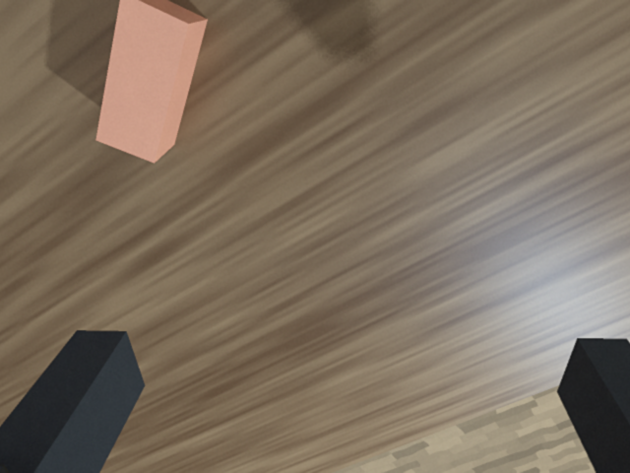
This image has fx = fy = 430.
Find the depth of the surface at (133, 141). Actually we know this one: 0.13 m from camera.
The depth is 0.13 m.
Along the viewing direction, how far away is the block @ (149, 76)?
Depth: 0.12 m.
